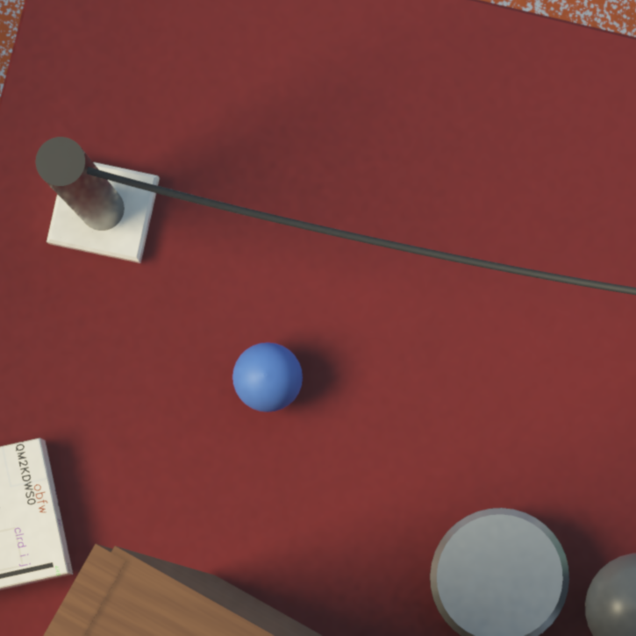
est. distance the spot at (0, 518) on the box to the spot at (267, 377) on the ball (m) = 0.19
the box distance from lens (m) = 2.43
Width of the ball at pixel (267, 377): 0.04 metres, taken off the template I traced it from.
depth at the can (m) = 2.31
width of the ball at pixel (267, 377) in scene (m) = 0.04
